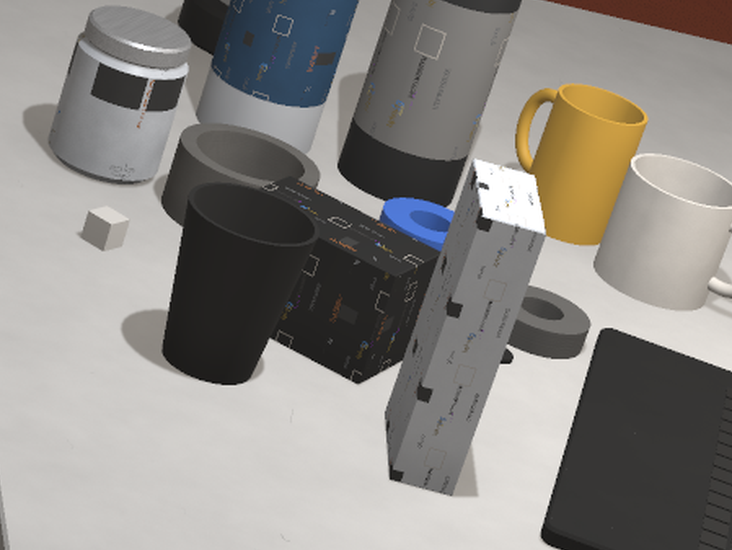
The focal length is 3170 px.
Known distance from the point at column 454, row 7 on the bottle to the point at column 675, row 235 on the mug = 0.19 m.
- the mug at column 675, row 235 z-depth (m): 1.9
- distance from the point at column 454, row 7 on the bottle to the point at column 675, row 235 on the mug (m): 0.19
